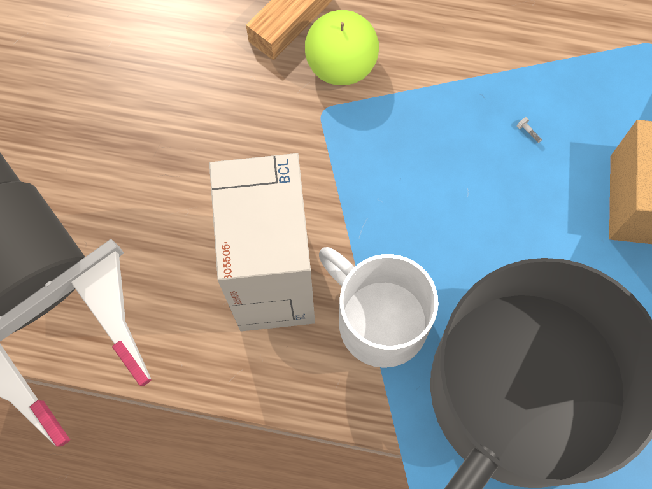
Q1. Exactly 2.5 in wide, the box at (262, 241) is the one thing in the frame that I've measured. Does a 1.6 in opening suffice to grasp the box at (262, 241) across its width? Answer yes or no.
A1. No.

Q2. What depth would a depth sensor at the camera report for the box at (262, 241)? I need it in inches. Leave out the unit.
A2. 24.2

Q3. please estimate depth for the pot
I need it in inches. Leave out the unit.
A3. 29.1

